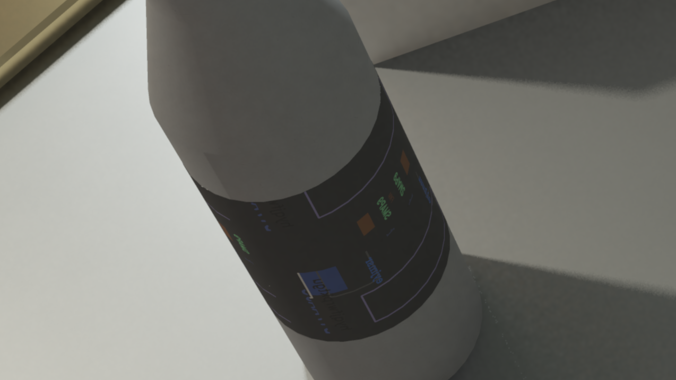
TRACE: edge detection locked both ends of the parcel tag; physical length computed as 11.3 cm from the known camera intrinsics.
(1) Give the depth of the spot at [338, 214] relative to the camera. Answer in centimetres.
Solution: roughly 66.8cm
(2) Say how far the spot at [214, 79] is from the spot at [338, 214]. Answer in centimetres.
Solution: roughly 6.3cm
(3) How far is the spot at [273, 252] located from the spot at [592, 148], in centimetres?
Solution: roughly 14.5cm
